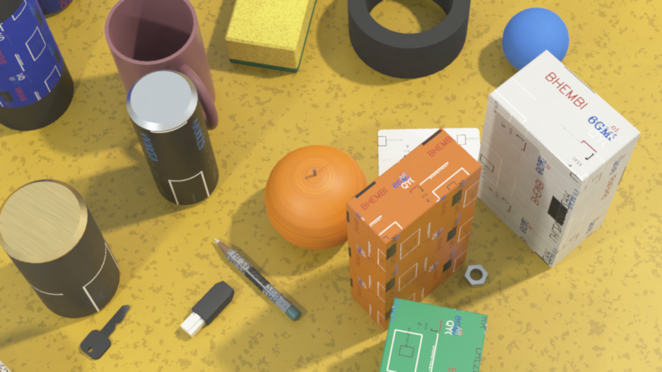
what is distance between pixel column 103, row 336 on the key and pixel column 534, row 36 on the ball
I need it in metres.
~0.43 meters

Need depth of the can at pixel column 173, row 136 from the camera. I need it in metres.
~0.83 meters

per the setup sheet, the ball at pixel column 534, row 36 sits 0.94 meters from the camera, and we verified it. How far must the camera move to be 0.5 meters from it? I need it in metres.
0.44 meters

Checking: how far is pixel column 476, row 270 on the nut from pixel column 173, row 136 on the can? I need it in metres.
~0.26 meters

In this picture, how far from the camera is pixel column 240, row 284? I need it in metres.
~0.91 meters

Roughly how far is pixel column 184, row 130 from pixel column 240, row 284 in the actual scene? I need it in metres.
~0.14 meters

